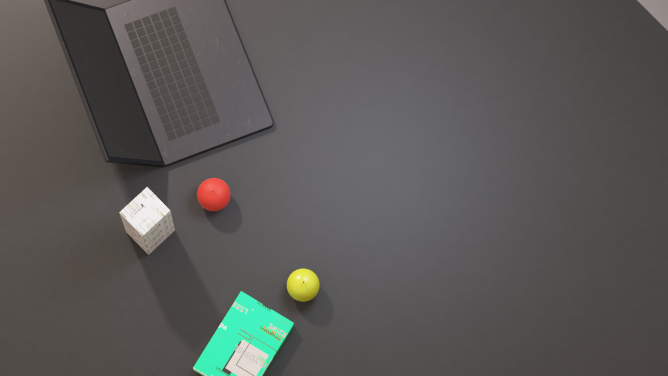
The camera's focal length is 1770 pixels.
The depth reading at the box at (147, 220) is 338 centimetres.
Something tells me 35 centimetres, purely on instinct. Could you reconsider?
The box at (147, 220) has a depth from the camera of 338 centimetres.
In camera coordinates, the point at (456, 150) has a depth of 363 centimetres.
